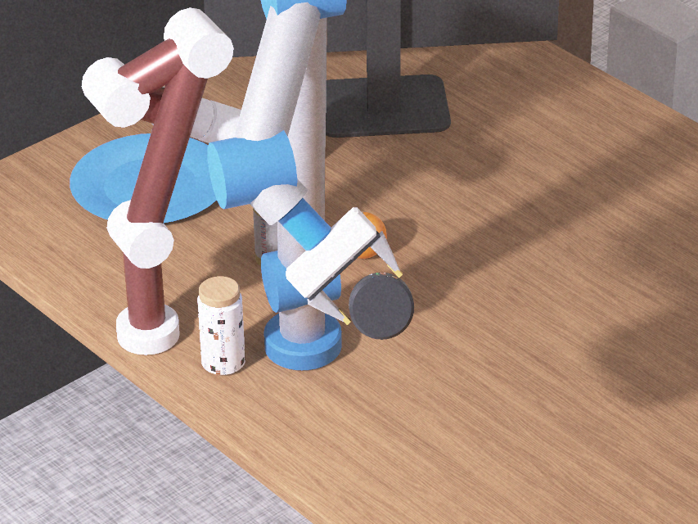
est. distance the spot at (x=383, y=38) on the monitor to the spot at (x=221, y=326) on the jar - 0.73 metres
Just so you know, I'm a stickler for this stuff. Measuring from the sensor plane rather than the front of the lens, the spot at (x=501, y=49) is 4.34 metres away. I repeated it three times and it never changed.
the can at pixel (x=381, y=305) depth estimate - 3.21 metres
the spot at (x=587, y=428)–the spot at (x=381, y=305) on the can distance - 0.47 metres
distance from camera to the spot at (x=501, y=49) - 4.34 metres
